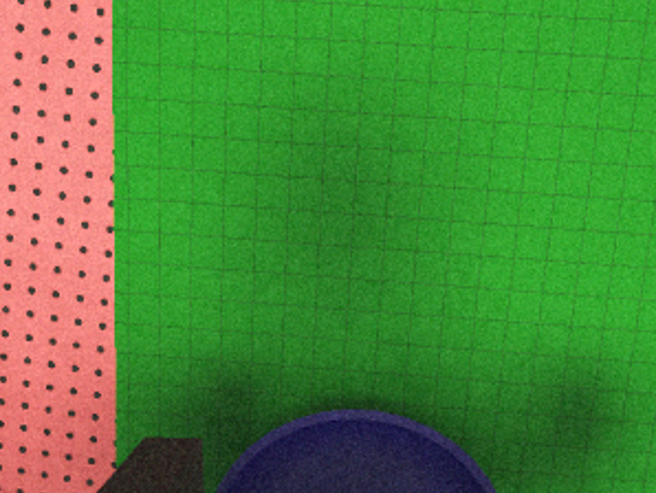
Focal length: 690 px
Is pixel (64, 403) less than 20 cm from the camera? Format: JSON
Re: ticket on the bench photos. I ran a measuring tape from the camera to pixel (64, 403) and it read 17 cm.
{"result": true}
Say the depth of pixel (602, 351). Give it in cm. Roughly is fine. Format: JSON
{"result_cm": 15}
